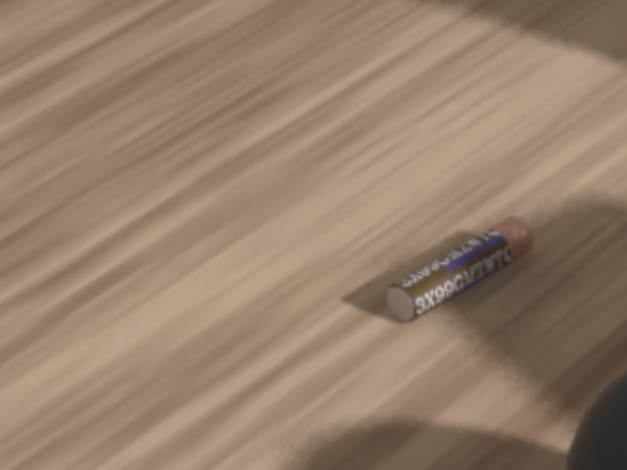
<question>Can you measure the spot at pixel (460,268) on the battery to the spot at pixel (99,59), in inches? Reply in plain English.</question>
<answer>The spot at pixel (460,268) on the battery and the spot at pixel (99,59) are 6.3 in apart.</answer>
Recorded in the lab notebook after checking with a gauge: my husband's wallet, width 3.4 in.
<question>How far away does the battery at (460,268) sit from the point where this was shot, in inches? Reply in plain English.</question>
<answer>Seen from the camera, the battery at (460,268) lies at a depth of 22.2 in.</answer>
